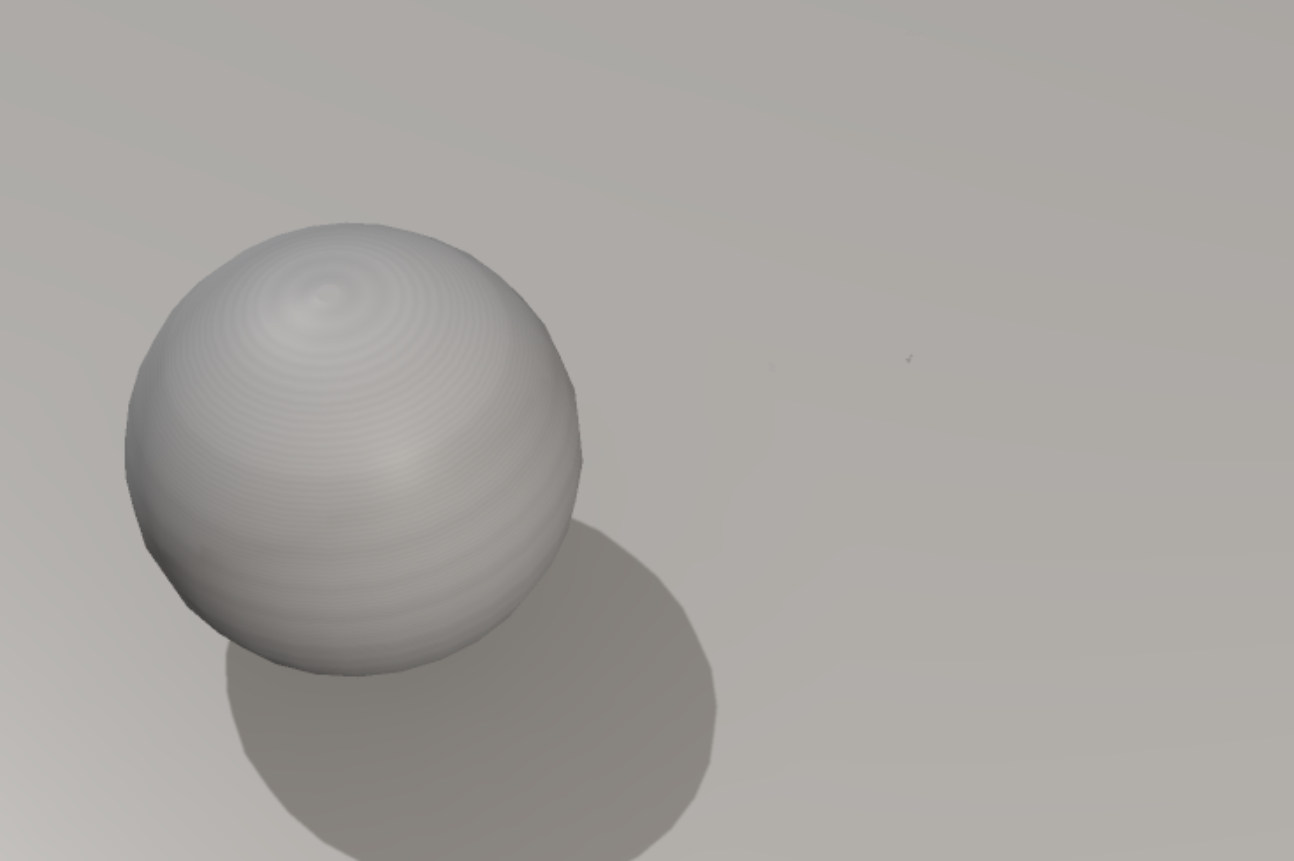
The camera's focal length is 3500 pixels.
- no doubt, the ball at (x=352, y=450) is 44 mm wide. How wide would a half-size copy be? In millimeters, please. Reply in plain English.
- It works out to 22 mm.
